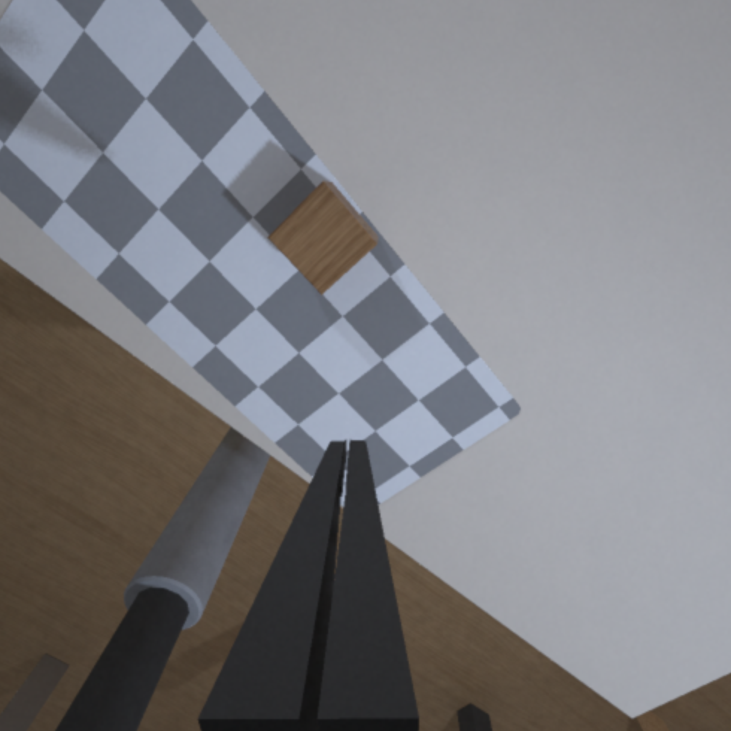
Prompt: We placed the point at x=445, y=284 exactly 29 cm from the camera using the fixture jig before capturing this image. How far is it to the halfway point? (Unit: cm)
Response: 14.5 cm

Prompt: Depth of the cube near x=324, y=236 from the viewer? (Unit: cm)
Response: 23.4 cm

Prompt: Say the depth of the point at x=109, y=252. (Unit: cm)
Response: 29 cm

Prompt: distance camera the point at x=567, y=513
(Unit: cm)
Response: 36.8 cm

